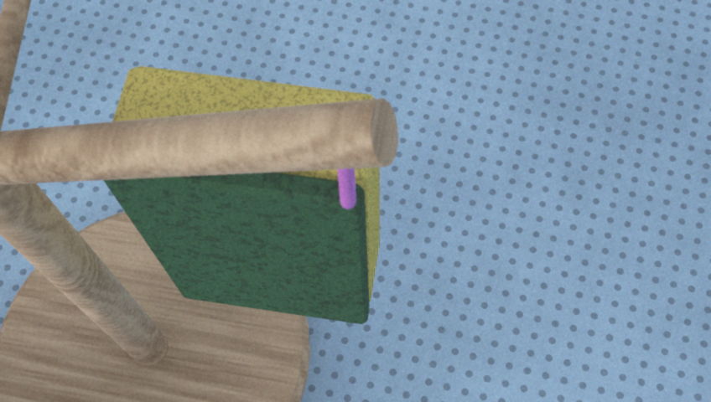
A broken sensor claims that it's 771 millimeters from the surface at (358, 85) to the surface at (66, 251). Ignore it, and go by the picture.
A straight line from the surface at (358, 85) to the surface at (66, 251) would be 225 millimeters long.
